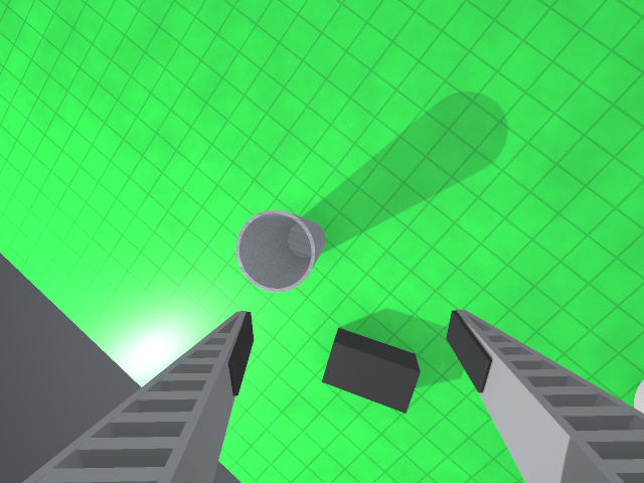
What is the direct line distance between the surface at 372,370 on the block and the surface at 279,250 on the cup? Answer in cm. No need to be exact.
about 15 cm
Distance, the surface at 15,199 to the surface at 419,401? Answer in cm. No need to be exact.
about 59 cm
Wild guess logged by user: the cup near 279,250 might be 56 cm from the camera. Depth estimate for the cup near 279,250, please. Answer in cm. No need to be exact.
about 31 cm
